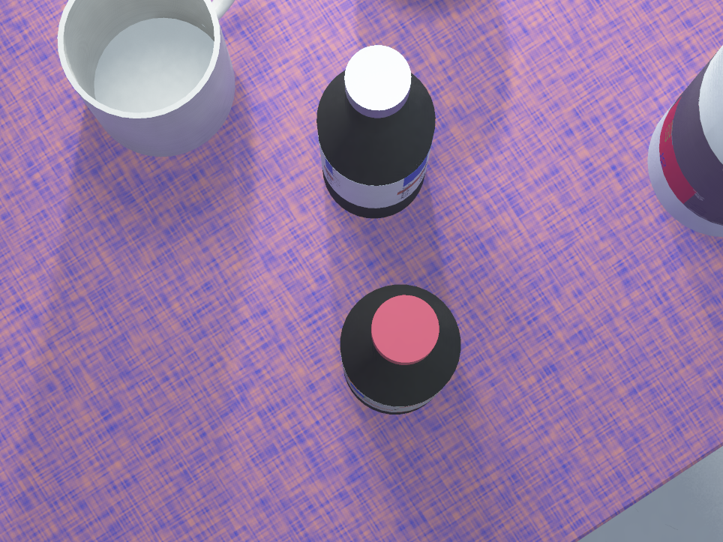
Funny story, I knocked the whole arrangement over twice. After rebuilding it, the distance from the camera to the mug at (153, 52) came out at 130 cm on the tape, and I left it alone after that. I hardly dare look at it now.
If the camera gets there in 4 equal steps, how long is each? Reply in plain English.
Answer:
Going by the figure you gave, it's 32.5 cm.
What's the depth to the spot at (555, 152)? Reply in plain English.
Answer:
The spot at (555, 152) has a depth from the camera of 129.7 cm.
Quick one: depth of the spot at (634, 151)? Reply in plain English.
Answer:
The camera is separated from the spot at (634, 151) by 129.7 cm.
